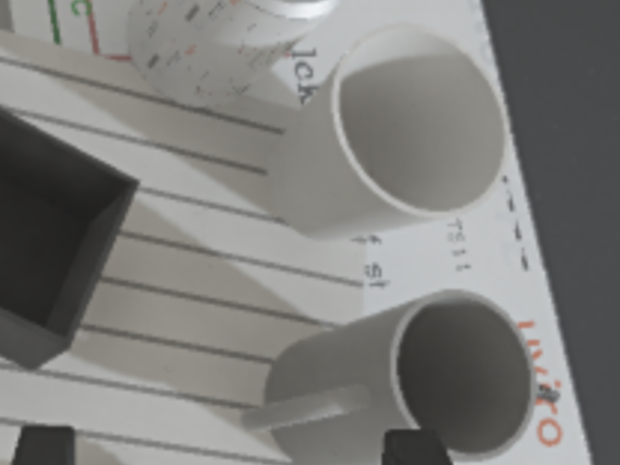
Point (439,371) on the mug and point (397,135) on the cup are 13 centimetres apart.
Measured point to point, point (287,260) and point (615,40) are 144 centimetres apart.
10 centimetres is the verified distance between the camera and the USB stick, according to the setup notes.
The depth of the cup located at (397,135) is 54 centimetres.
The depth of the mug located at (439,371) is 49 centimetres.
